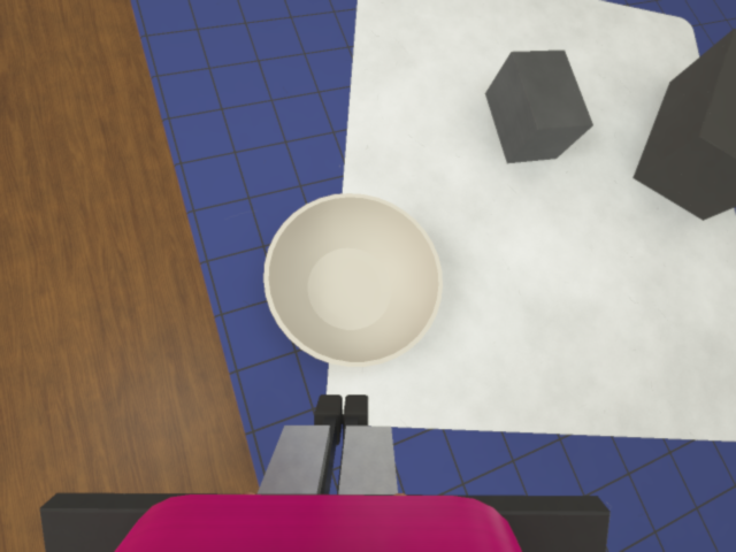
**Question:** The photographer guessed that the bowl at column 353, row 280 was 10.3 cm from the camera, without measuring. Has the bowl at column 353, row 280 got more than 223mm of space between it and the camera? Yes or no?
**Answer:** yes

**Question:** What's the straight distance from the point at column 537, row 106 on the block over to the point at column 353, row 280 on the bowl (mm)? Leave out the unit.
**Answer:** 202

